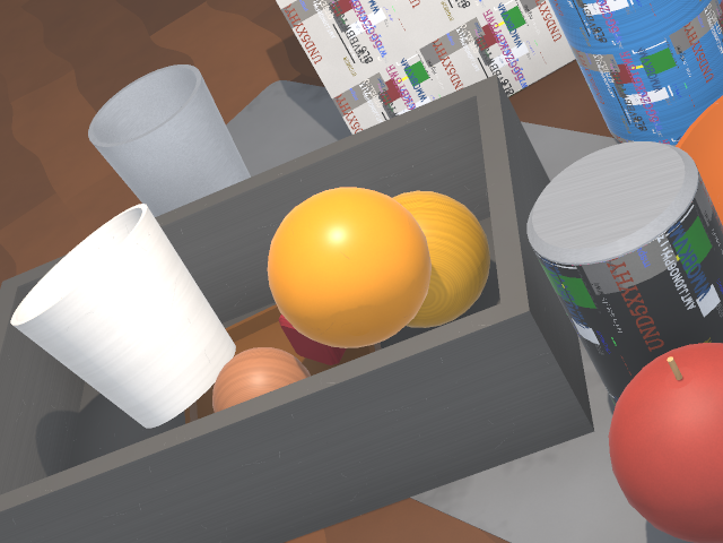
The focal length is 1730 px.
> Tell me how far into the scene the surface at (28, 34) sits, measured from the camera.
Approximately 57.1 in.
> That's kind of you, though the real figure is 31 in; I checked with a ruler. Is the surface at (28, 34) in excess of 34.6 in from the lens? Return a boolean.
False
